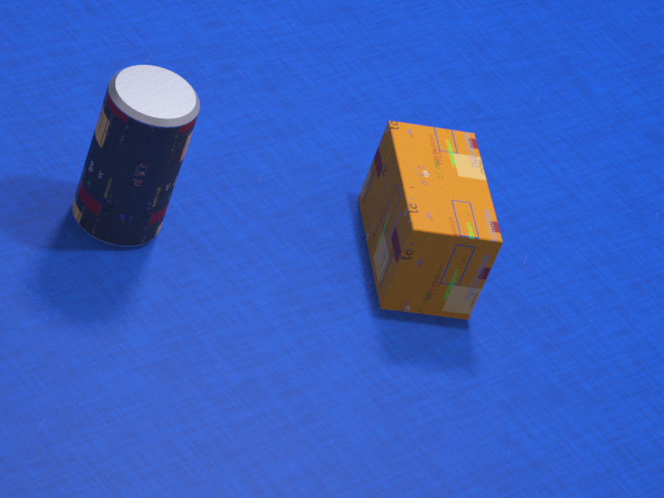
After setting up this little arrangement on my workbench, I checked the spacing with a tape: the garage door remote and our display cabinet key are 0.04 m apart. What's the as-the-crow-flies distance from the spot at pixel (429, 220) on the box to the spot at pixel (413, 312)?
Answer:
0.08 m
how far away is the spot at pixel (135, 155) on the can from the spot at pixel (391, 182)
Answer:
0.21 m
